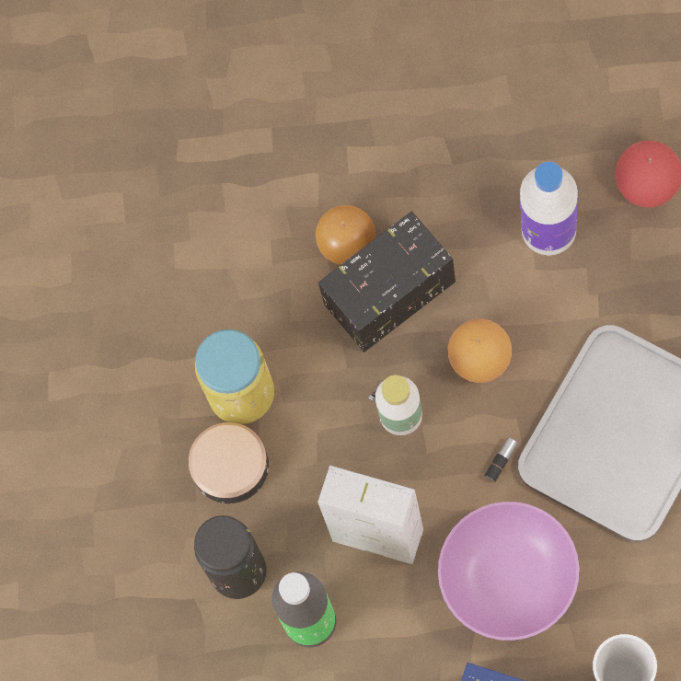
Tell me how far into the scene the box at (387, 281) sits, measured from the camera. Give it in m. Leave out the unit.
2.68
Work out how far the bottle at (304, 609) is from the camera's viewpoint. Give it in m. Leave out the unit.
2.51
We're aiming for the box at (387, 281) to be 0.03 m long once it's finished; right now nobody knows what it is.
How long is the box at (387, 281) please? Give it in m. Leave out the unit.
0.14
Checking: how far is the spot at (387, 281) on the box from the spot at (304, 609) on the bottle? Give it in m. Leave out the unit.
0.39
